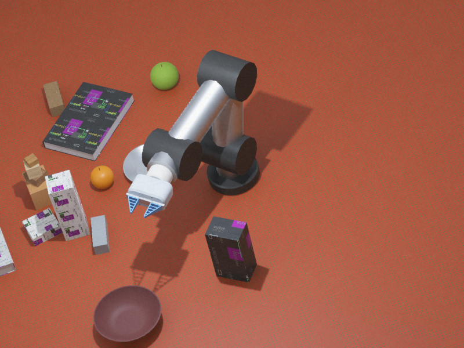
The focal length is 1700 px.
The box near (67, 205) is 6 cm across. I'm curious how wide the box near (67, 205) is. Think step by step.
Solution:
Actual size = 6.0 cm (from the question)
So the width is 6.0 cm.
